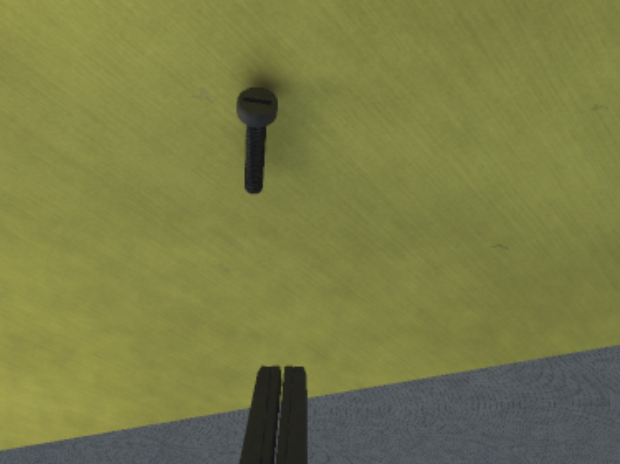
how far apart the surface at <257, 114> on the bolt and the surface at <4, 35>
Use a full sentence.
The surface at <257, 114> on the bolt and the surface at <4, 35> are 4.7cm apart.
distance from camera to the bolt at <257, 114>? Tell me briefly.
The bolt at <257, 114> is at a depth of 13.9cm.
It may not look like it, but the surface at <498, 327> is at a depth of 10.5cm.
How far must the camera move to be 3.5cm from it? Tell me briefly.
Going by the figure you gave, it's 7cm.
